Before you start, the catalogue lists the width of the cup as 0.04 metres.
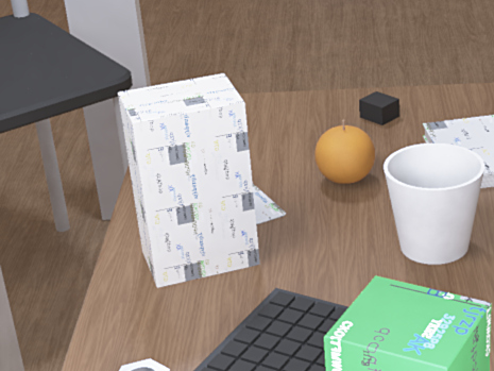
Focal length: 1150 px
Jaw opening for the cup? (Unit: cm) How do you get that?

Actual span ≈ 4.0 cm, as given
Answer: 4.0 cm
